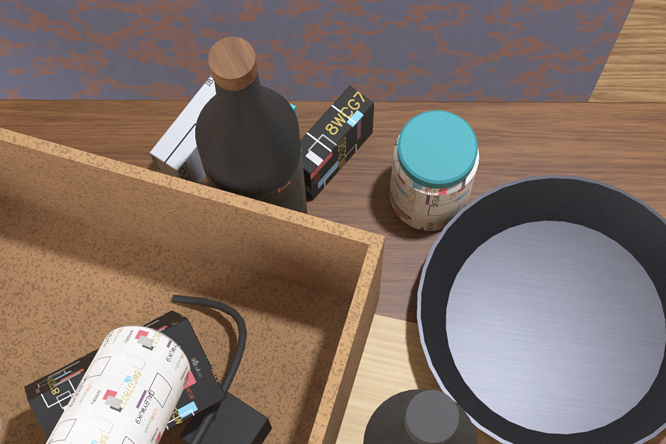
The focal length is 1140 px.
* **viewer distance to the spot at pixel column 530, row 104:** 104.2 cm.
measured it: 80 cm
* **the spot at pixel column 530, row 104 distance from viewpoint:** 80 cm.
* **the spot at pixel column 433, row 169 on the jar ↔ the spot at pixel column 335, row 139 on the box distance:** 8 cm.
